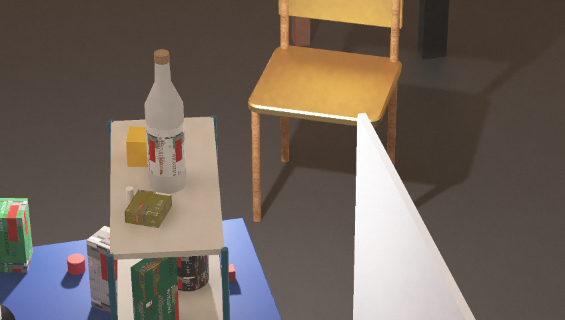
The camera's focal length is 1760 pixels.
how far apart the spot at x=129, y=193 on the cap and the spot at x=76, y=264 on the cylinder 0.76 m
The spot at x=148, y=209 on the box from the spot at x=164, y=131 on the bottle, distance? 0.16 m
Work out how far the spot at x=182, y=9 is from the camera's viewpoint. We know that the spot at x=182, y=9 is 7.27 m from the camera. 7.27 m
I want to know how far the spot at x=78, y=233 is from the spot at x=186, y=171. 2.36 m
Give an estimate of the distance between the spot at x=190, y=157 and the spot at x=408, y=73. 3.24 m
